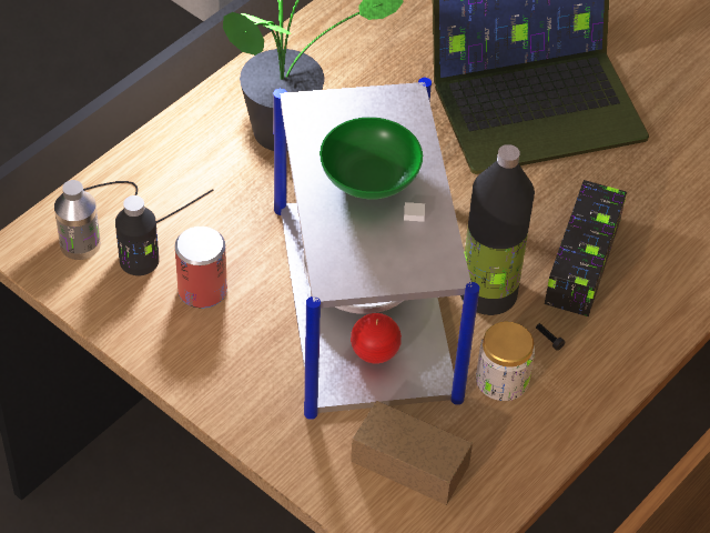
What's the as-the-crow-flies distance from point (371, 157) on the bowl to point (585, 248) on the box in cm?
38
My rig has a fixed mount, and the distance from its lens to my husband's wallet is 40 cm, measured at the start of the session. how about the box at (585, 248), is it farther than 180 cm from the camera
Yep
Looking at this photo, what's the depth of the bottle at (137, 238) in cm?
262
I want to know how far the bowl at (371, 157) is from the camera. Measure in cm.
250
